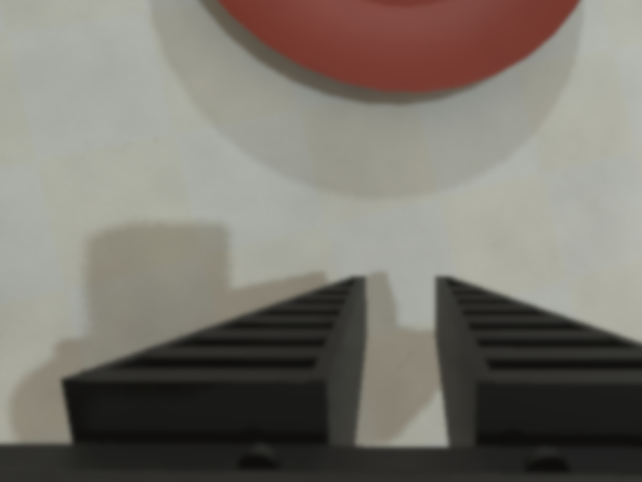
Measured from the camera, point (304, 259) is 0.15 meters away.
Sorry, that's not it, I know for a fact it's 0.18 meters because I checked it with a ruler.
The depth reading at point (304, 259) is 0.18 meters.
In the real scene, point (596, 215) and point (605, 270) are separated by 0.03 meters, point to point.
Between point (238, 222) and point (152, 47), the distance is 0.08 meters.
